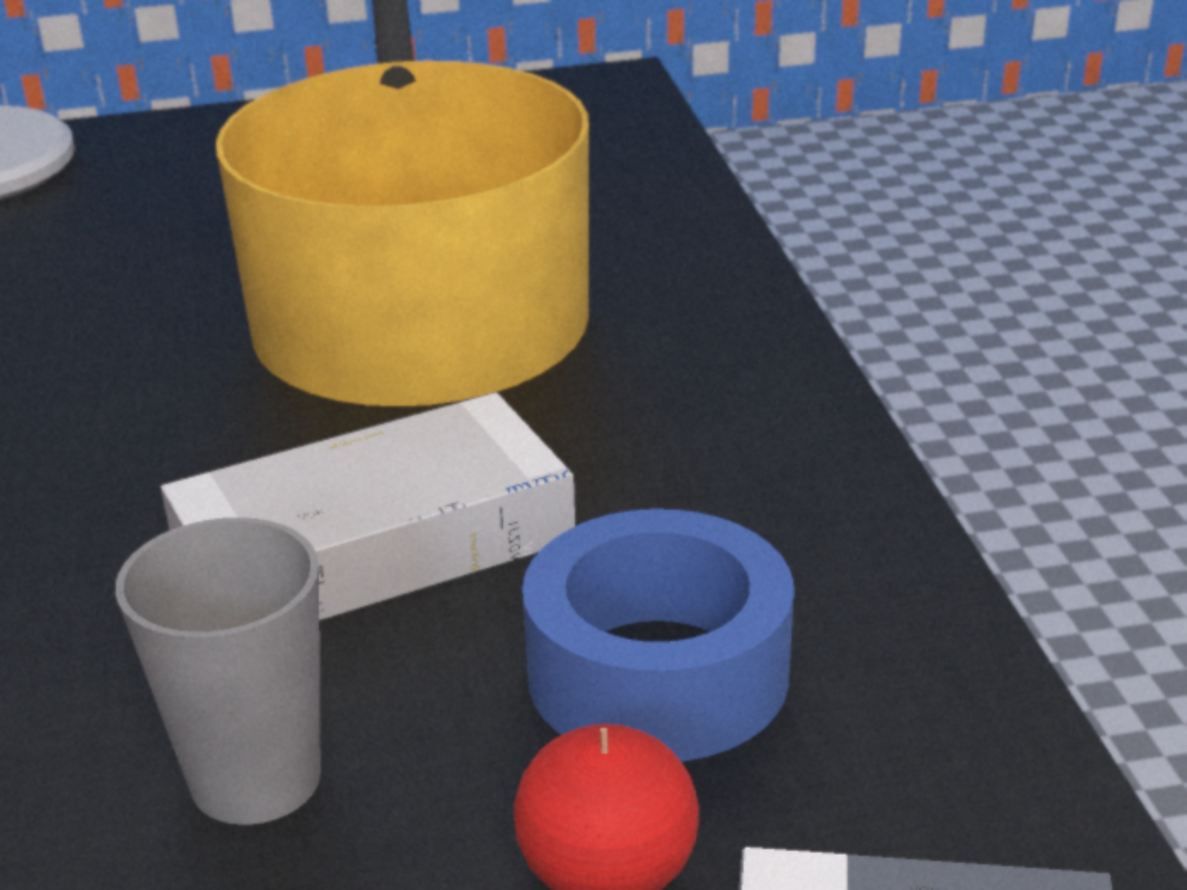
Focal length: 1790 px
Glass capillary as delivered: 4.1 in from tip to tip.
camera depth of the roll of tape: 30.9 in
